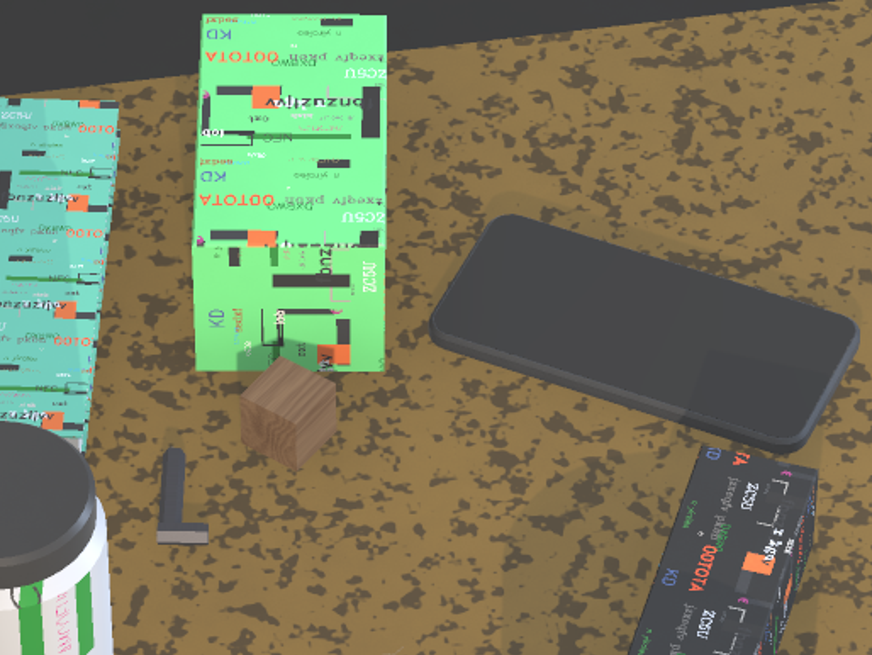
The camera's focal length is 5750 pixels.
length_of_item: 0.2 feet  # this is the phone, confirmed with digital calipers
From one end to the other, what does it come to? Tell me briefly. You said it's 0.2 feet.
